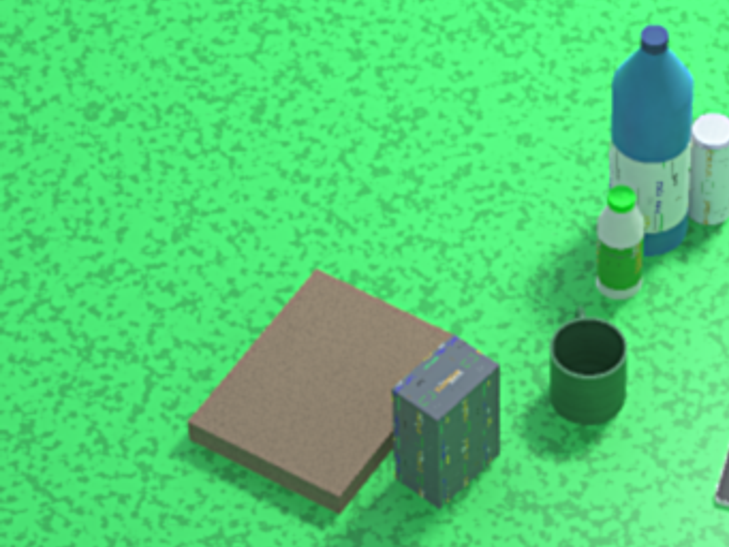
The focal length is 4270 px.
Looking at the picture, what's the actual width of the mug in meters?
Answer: 0.08 m
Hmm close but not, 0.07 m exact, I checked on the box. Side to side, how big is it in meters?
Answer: 0.07 m
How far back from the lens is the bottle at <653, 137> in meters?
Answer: 3.92 m
